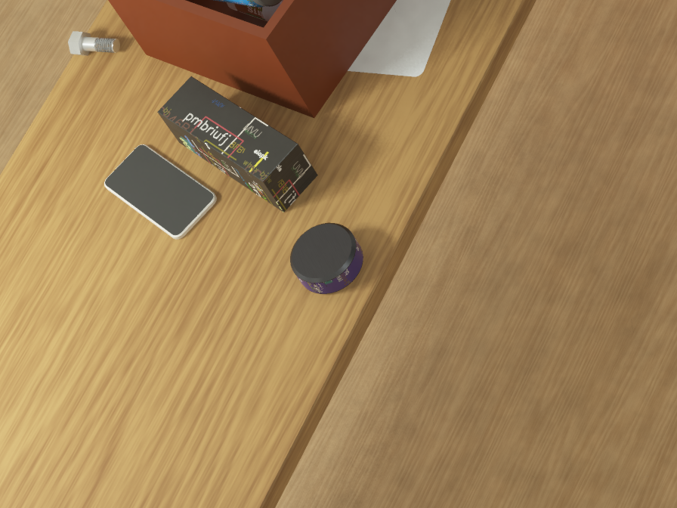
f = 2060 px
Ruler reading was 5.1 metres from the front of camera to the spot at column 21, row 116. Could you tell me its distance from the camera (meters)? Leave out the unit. 5.1
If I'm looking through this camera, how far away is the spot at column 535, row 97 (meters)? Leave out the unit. 4.6
